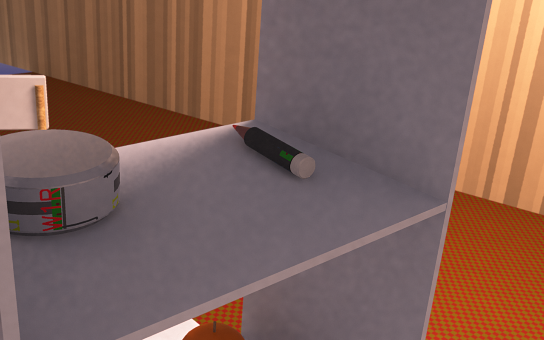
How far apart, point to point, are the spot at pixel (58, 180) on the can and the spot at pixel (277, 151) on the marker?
Around 6.7in, point to point.
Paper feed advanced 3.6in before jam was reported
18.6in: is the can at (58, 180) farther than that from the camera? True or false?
False
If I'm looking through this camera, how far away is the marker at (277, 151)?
It's about 18.2in away.
